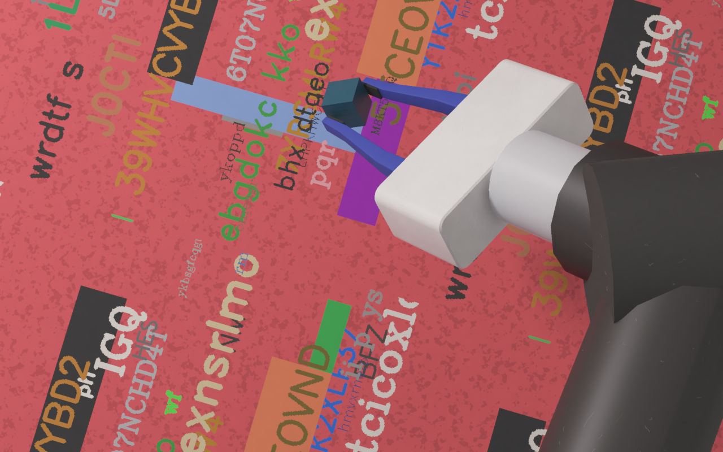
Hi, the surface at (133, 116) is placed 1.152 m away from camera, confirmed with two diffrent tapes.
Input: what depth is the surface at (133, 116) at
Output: 1.152 m
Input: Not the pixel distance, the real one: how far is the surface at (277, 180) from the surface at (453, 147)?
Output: ~0.277 m
